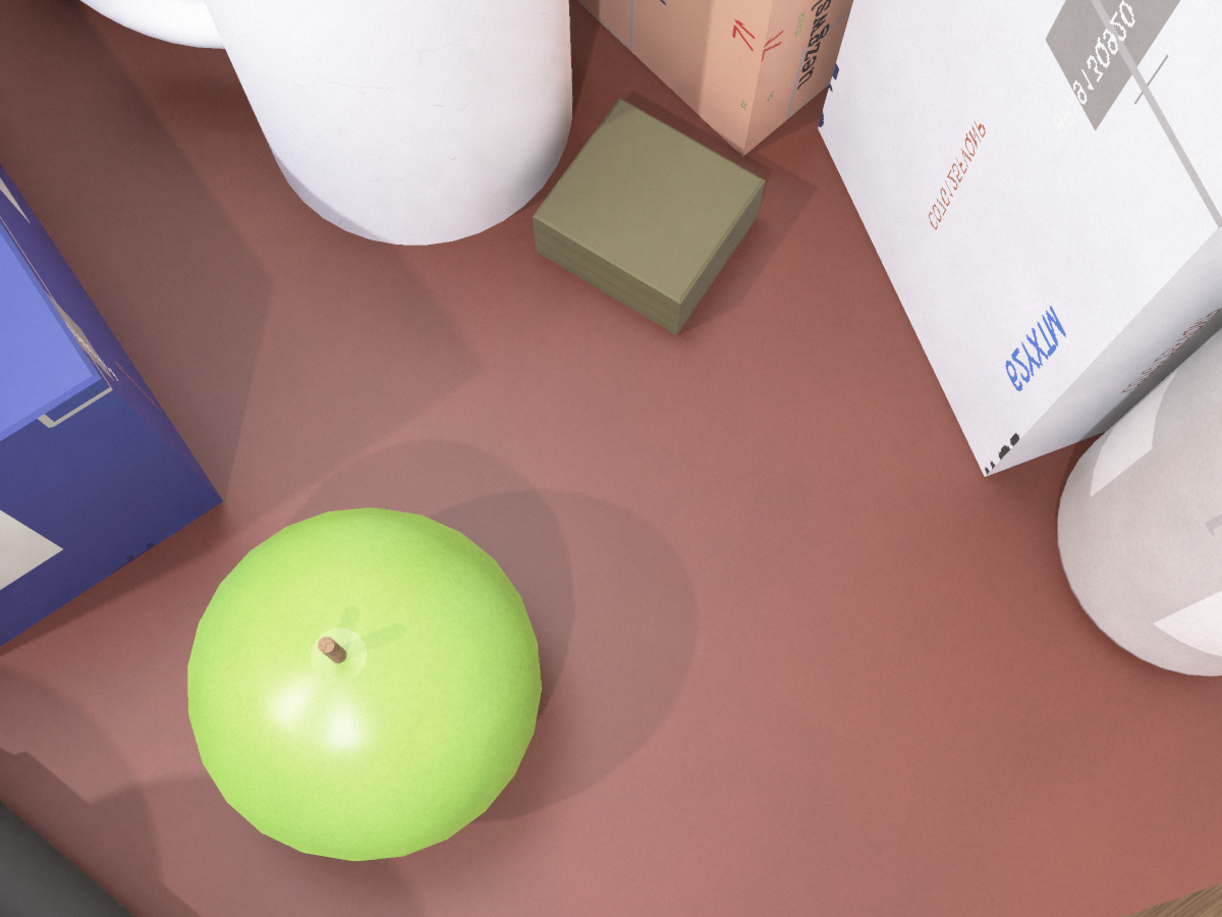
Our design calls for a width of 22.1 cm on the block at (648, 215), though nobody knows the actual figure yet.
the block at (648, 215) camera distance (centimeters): 27.7
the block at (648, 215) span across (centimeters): 3.7
